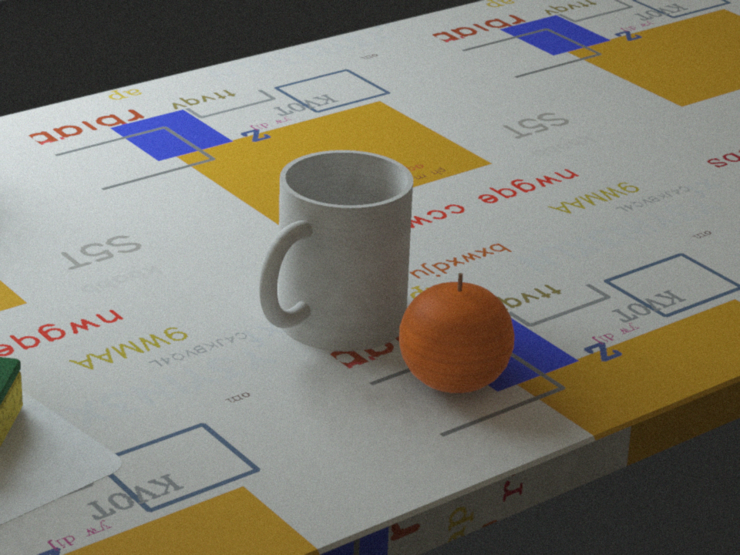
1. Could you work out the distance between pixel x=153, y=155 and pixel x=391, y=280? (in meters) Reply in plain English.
Pixel x=153, y=155 and pixel x=391, y=280 are 0.289 metres apart.
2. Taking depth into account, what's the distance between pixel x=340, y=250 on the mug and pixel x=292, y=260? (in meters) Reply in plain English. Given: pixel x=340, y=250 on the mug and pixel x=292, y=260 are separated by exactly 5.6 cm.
The Euclidean distance from pixel x=340, y=250 on the mug to pixel x=292, y=260 measures 0.056 metres.
